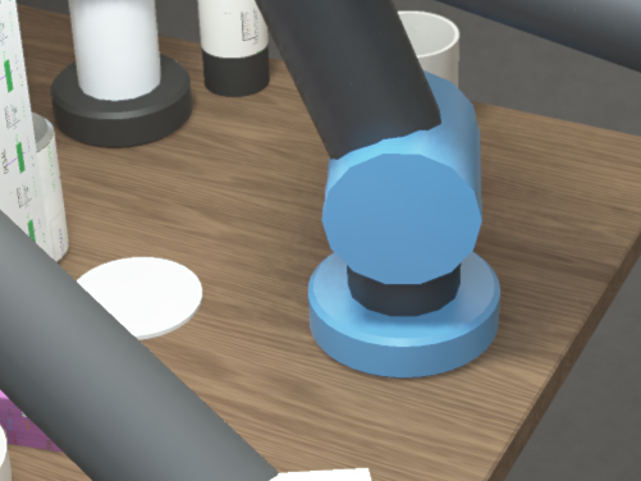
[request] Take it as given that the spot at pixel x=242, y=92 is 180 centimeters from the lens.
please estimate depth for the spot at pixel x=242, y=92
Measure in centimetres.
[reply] 180 centimeters
